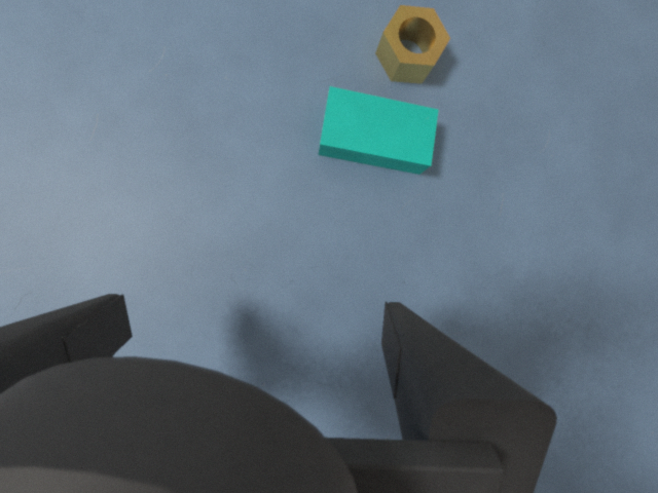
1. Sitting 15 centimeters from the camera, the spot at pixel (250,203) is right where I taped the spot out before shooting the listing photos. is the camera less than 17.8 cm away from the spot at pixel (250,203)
yes
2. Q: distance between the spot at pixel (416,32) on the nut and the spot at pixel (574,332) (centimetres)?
Straight line: 17.3 cm.
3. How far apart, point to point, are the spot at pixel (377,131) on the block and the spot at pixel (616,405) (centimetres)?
Straight line: 18.4 cm.
